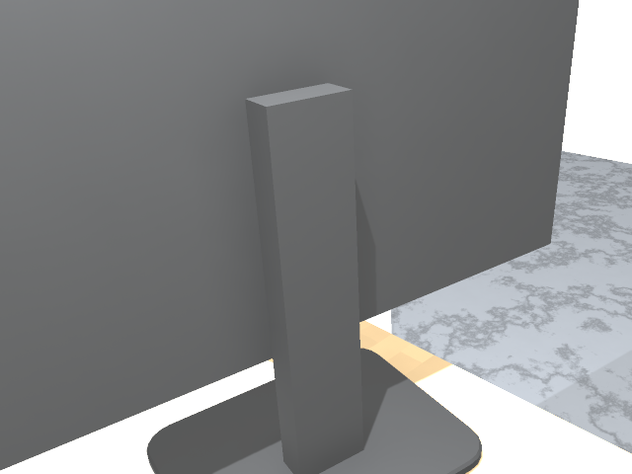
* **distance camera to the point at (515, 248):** 52.7 centimeters.
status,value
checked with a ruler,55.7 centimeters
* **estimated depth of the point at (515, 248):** 55.7 centimeters.
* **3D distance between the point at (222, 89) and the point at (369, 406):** 31.1 centimeters.
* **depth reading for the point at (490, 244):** 53.6 centimeters.
